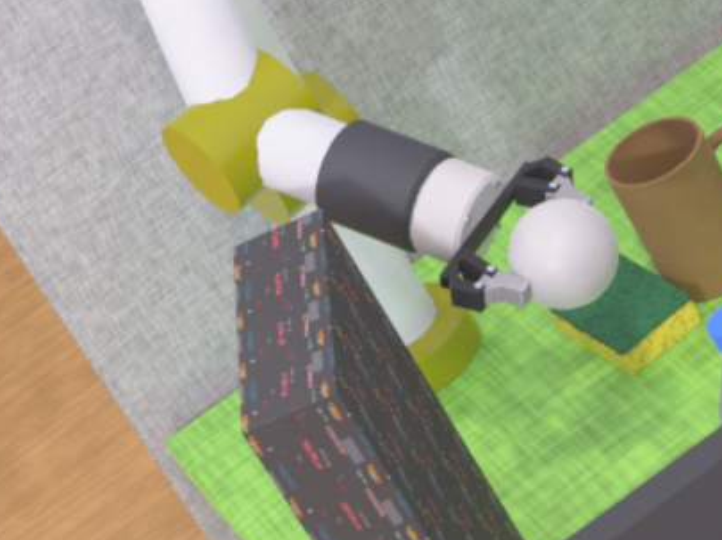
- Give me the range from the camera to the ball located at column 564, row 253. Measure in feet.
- Around 8 feet
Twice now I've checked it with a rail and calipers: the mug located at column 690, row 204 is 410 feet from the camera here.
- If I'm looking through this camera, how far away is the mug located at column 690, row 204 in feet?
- It looks closer to 9 feet, so I'd double-check that 410 feet.
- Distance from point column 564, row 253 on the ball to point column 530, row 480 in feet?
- Around 1 foot
